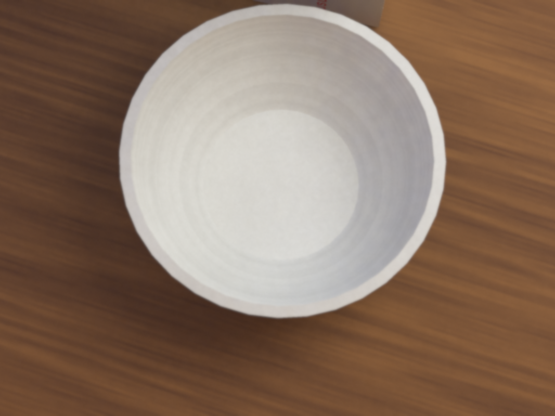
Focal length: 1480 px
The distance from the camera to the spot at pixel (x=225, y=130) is 42 centimetres.
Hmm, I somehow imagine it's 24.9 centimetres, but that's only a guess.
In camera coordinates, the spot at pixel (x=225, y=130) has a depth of 42 centimetres.
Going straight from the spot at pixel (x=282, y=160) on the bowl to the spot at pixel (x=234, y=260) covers 3.3 centimetres.
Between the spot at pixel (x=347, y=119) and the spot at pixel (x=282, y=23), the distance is 3.5 centimetres.
